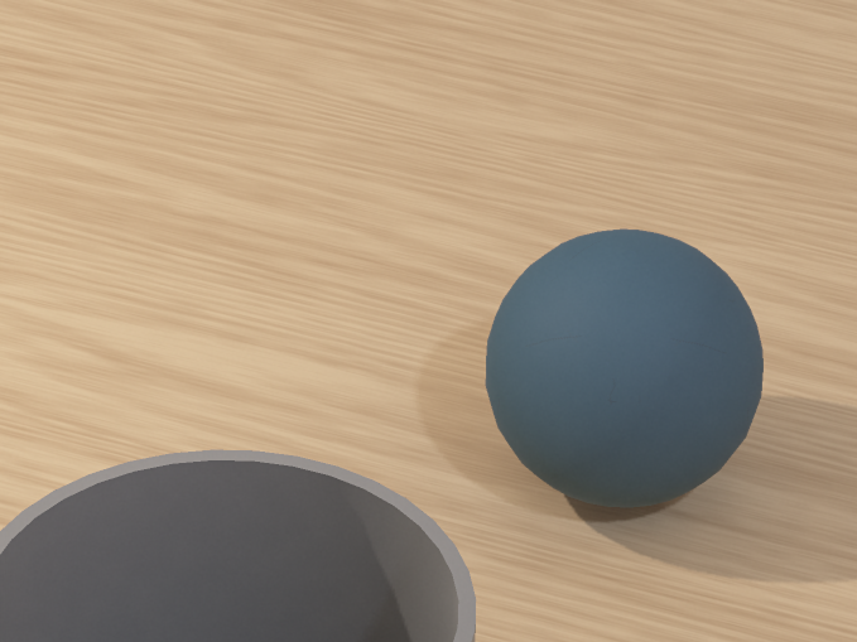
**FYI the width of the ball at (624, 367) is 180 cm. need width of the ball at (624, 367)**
About 5.7 cm, going by the photo. Is 180 cm a typo?

